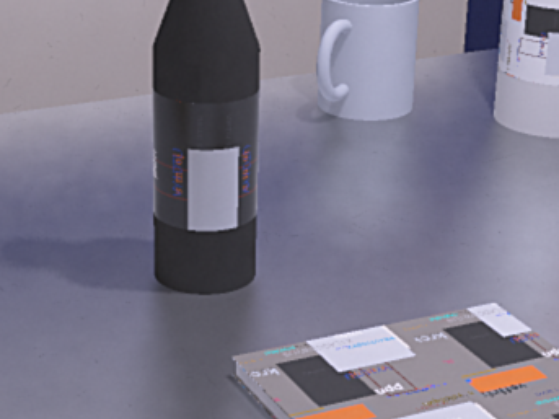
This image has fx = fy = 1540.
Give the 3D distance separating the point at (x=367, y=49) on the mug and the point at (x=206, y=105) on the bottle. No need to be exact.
33 centimetres
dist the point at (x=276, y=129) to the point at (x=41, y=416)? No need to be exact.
44 centimetres
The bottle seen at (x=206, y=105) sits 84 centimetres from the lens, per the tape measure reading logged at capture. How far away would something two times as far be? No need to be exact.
168 centimetres
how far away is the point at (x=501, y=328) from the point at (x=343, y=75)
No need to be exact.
38 centimetres
